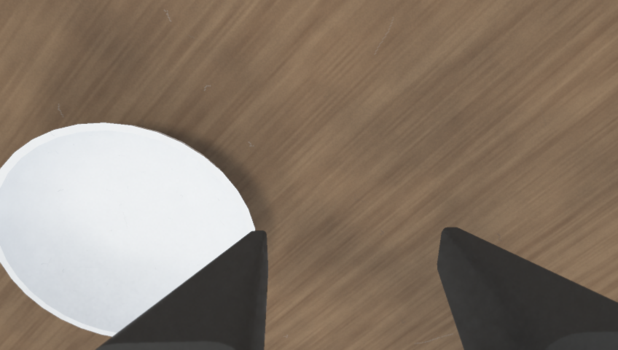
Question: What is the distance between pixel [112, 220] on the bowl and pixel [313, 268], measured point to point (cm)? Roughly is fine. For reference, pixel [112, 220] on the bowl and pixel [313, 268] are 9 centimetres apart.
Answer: 9 centimetres

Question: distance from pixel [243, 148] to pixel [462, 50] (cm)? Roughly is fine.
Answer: 9 centimetres

